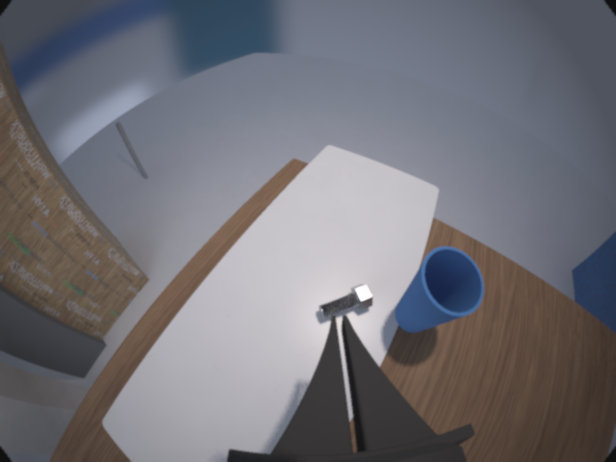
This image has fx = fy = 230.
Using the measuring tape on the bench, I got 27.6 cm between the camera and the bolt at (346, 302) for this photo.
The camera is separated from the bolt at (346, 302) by 27.6 cm.
